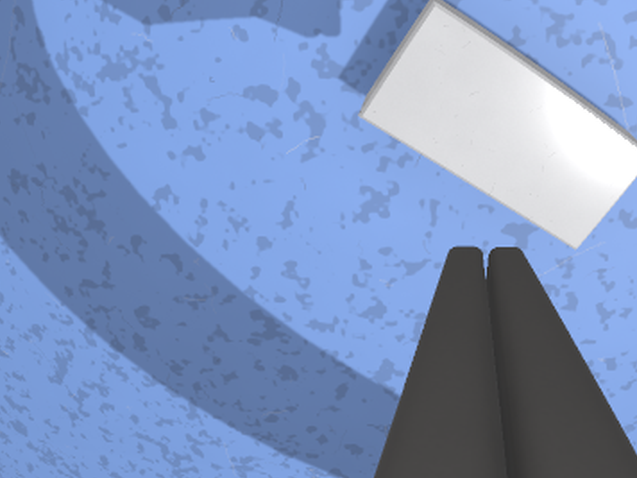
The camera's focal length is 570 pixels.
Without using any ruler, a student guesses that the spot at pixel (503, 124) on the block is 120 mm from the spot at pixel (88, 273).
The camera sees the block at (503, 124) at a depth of 190 mm.
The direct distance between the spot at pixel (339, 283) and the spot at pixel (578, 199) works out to 117 mm.
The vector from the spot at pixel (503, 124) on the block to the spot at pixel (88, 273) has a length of 223 mm.
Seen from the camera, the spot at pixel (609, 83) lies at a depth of 201 mm.
